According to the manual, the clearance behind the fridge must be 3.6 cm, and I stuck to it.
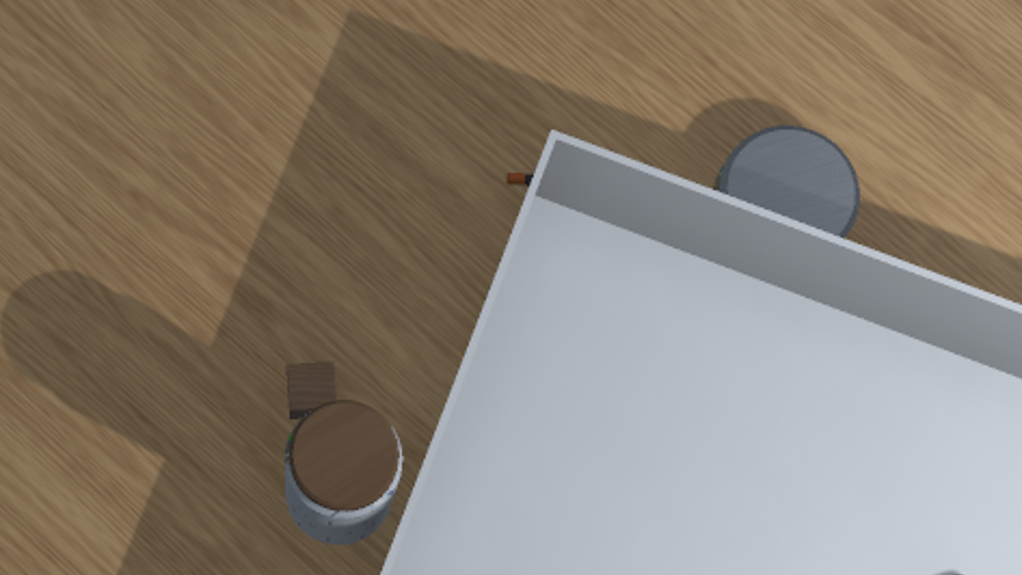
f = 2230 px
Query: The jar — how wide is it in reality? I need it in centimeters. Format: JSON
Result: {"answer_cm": 6.1}
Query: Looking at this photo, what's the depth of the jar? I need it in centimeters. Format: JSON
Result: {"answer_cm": 119.1}
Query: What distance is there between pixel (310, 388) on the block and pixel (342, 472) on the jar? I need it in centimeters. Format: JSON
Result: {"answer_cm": 13.8}
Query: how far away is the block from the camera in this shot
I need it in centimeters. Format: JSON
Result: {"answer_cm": 132.2}
